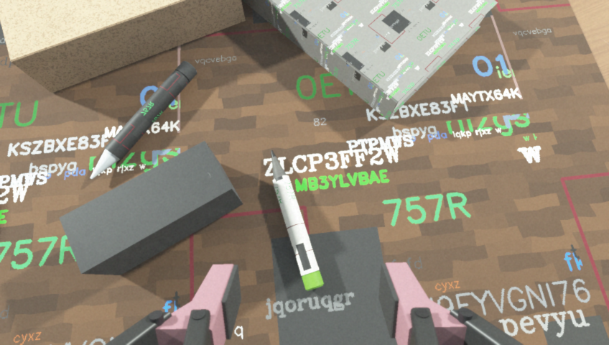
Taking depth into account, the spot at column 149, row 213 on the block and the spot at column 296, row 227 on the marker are 9.1 centimeters apart.
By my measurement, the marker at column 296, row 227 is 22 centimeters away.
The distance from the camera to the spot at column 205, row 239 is 22.9 centimeters.
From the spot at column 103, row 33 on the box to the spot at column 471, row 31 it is 28.5 centimeters.
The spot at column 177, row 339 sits 11.4 centimeters from the camera.
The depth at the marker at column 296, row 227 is 22 centimeters.
